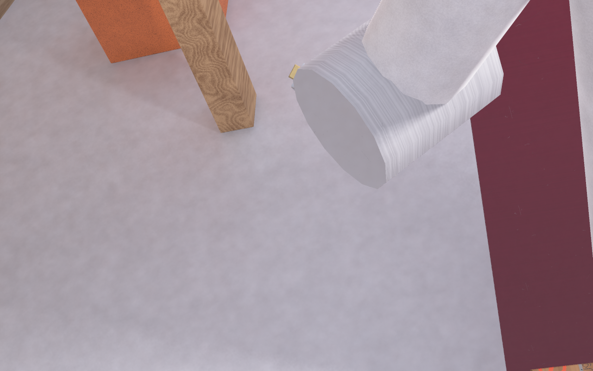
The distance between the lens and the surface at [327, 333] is 1673 mm.
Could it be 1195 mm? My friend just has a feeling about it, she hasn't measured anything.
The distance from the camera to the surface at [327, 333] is 1673 mm.
